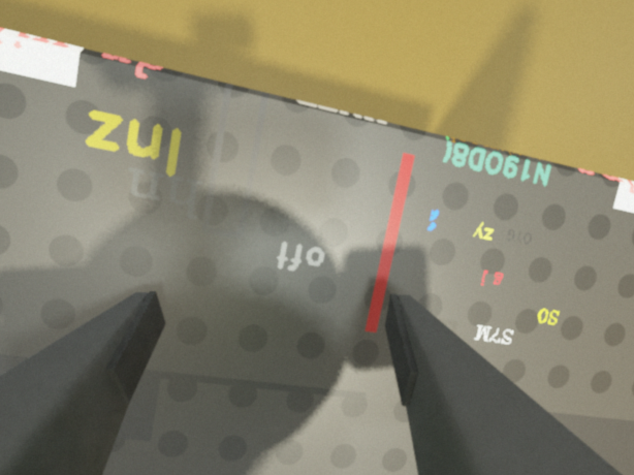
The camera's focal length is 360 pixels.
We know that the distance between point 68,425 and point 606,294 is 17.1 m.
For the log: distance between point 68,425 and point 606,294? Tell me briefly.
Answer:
It looks closer to 17.1 cm, so I'd double-check that 17.1 m.
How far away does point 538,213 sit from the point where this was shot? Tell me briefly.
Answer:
It's 12.7 cm away.
